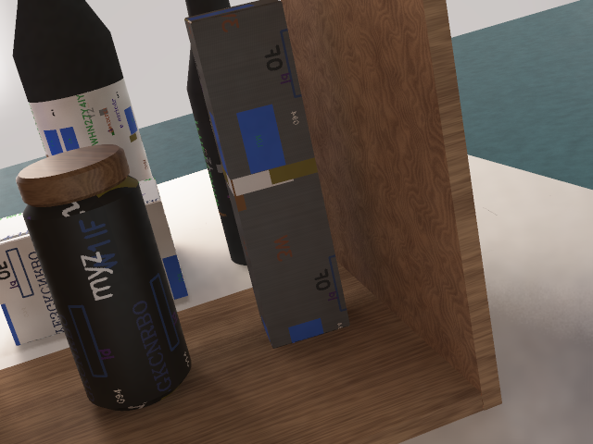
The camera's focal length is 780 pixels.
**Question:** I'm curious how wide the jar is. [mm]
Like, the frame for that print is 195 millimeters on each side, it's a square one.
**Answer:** 58 millimeters

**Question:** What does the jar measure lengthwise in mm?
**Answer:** 140 millimeters

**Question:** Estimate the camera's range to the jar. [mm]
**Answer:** 384 millimeters

